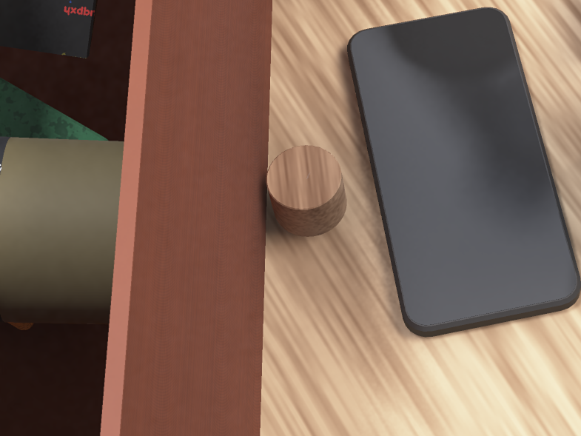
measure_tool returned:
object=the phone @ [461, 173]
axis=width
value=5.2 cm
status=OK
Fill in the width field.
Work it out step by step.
Physical size = 5.2 cm (as stated)
No estimate is needed, so the answer is 5.2 cm.
